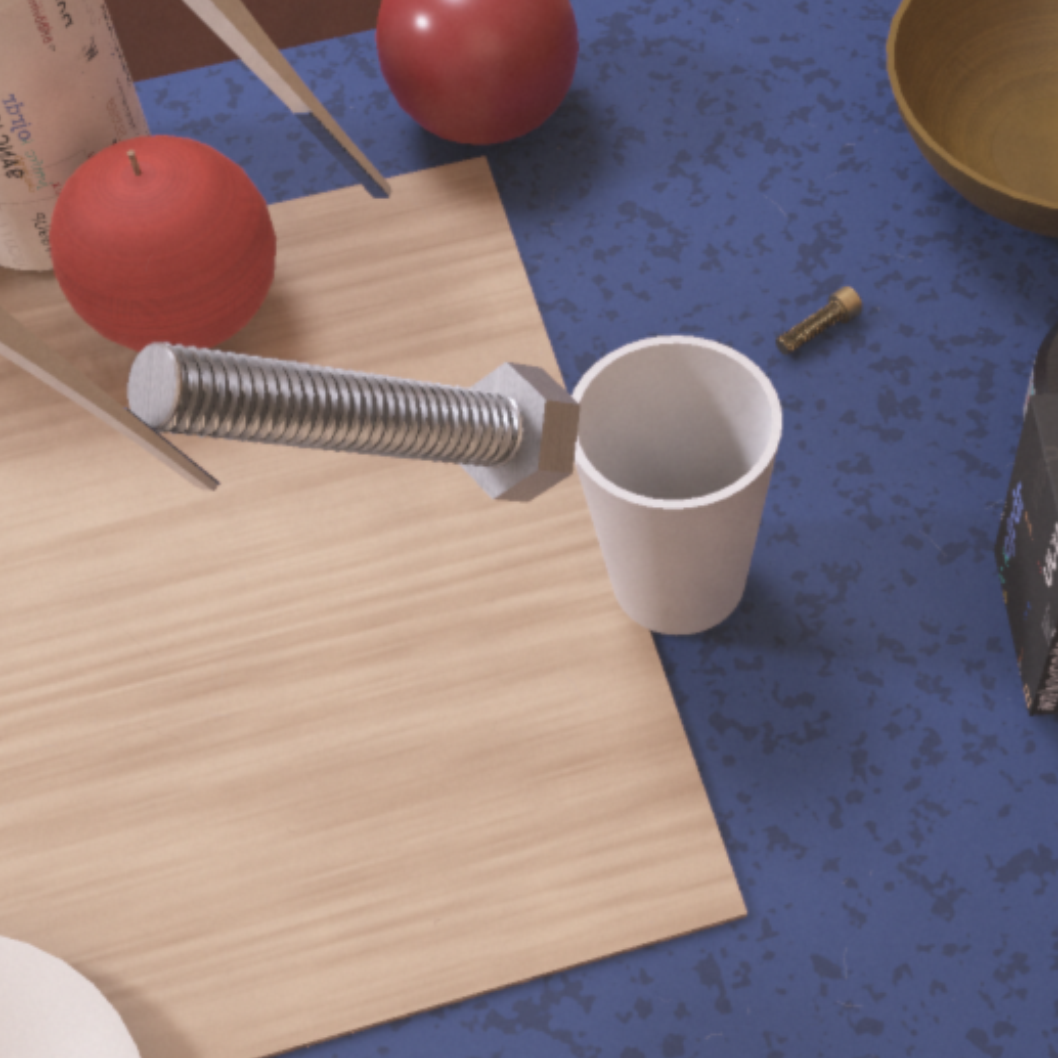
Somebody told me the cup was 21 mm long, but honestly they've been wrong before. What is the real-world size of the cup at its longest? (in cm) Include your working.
Depth: about 62.0 cm
Endpoints: (677, 336), (677, 633)
Apparent size = 633 - 336 = 297 px
Focal length: about 1870 px
Actual size = depth * apparent size / focal length = 62.0 * 297 / 1870 = 9.8 cm
